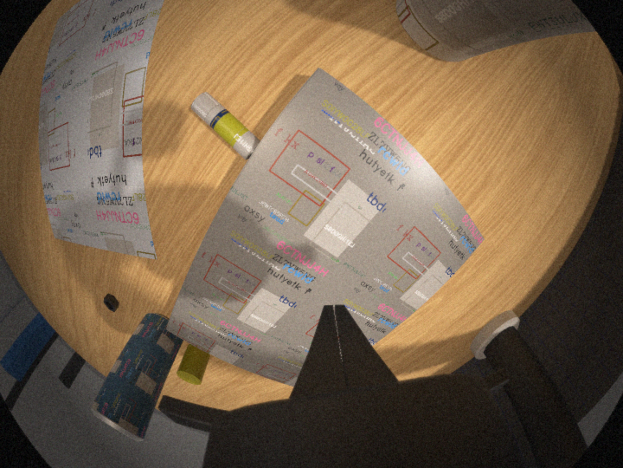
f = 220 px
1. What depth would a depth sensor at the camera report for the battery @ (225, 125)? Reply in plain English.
Depth: 105mm.
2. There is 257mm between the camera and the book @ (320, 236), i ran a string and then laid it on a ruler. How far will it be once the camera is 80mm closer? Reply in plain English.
It works out to 177mm.
